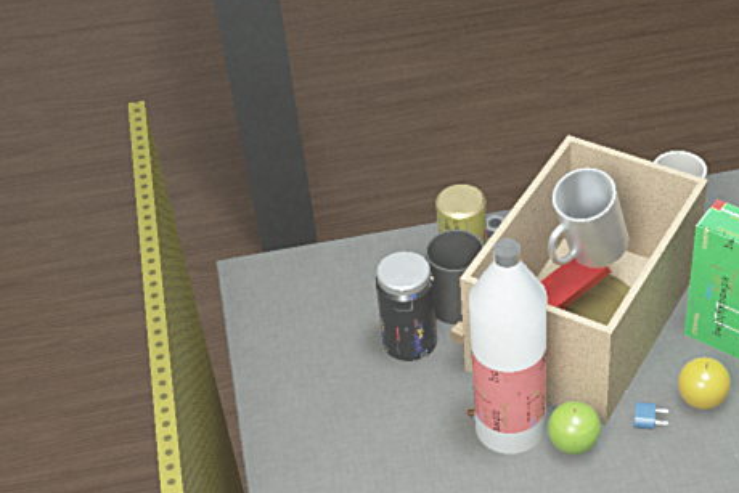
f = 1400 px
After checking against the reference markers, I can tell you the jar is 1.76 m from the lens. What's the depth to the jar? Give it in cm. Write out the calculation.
Depth: about 176.0 cm (your figure)
There's nothing to calculate: the depth is 176.0 cm.
